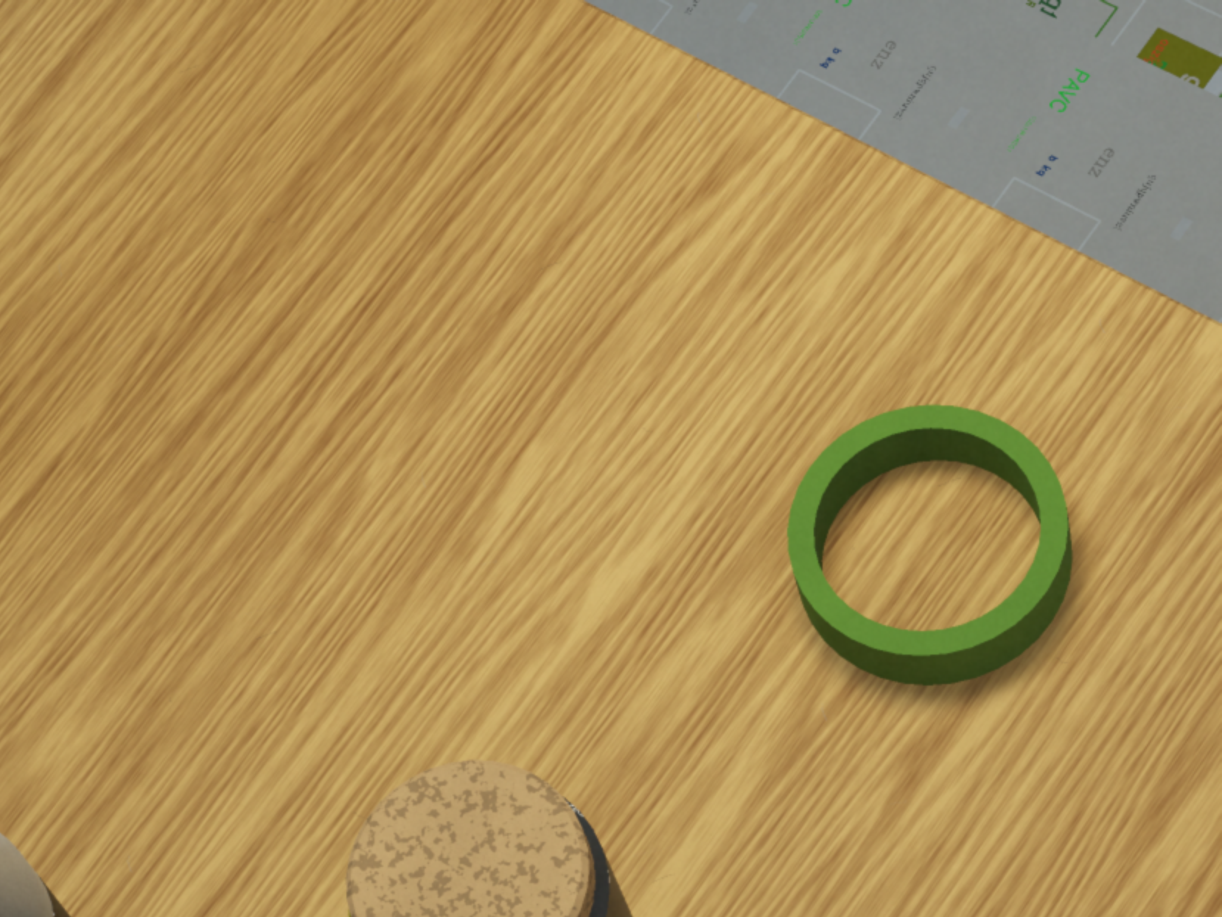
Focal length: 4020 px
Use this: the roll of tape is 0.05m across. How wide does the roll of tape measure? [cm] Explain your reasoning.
Real size = 5.0 cm (given)
Answer: 5.0 cm
